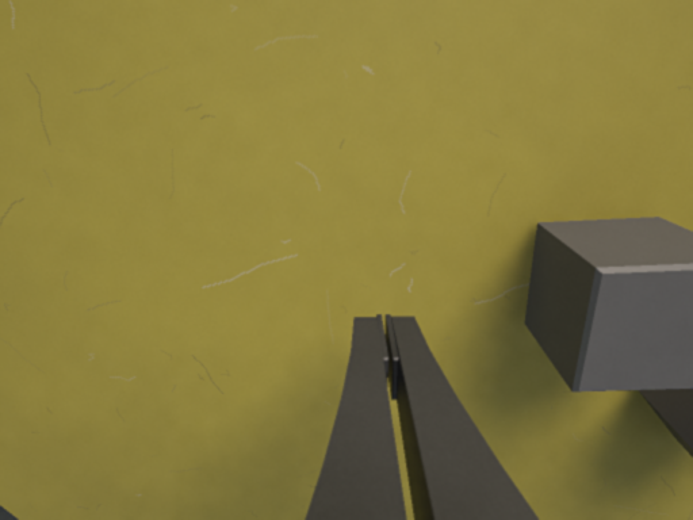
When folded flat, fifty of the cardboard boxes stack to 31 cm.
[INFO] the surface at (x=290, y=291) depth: 14 cm
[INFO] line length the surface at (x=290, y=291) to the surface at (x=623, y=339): 10 cm
